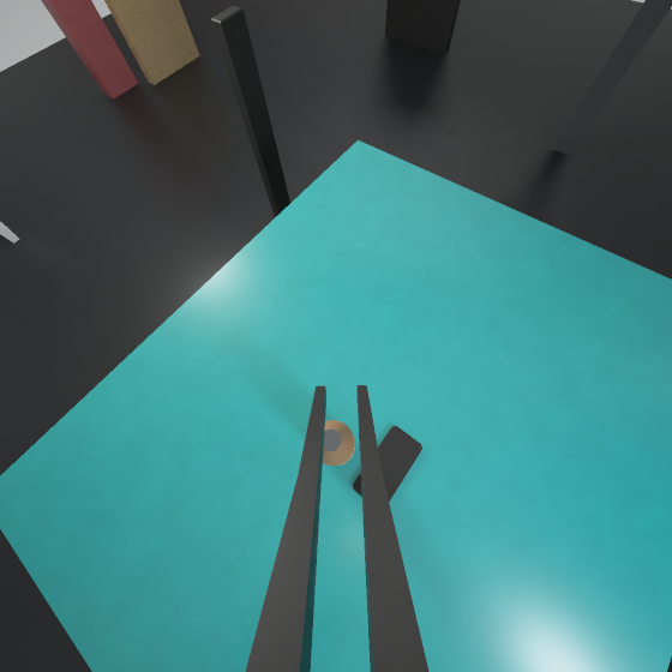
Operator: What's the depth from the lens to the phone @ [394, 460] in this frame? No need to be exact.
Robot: 57cm
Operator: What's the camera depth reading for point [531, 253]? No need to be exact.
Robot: 75cm
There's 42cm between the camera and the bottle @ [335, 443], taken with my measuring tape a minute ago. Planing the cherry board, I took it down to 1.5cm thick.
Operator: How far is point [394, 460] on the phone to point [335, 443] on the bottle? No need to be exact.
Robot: 21cm
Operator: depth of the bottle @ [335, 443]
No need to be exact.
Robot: 42cm
